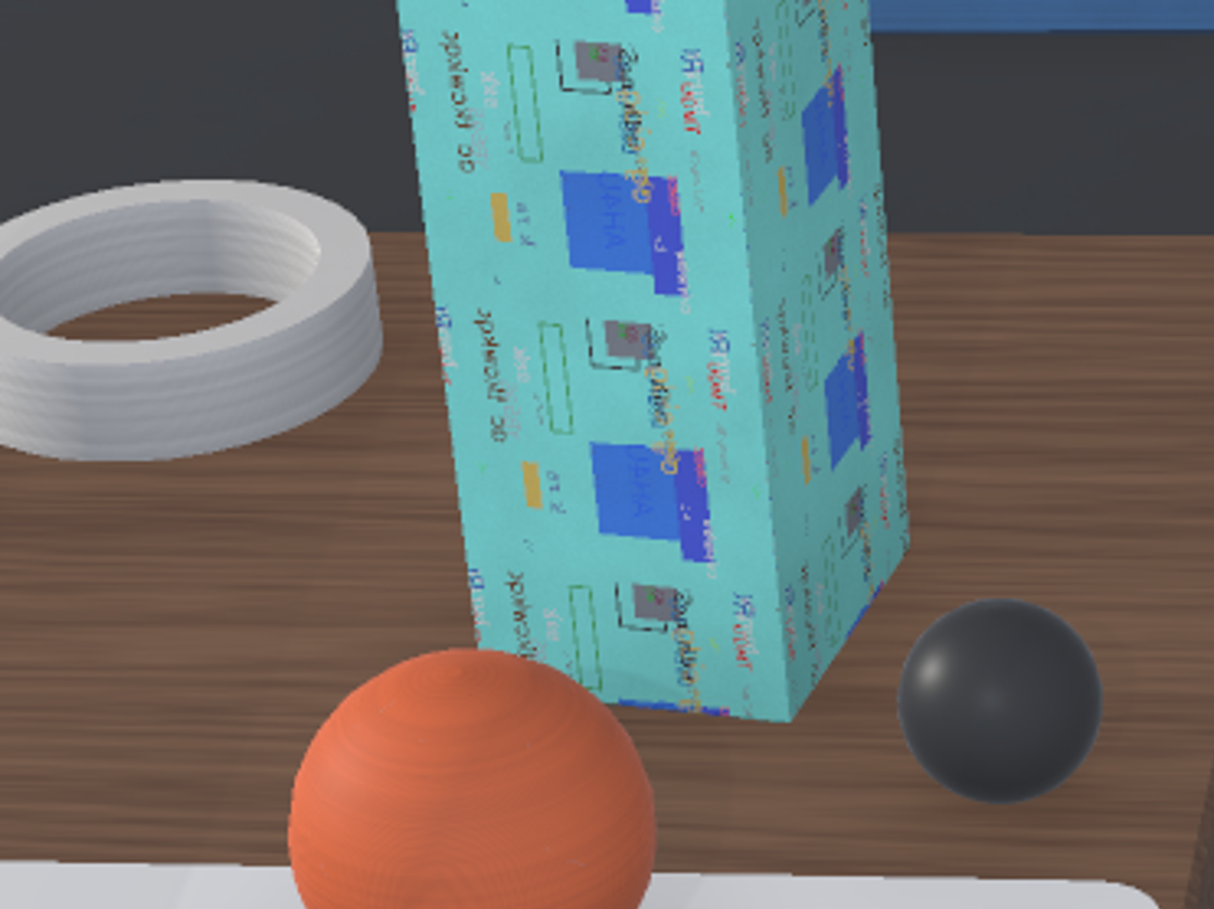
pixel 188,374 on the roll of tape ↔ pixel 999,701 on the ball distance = 26 cm
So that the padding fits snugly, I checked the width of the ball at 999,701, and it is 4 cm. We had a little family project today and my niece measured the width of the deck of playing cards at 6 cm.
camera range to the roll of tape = 121 cm
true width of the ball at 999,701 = 4 cm
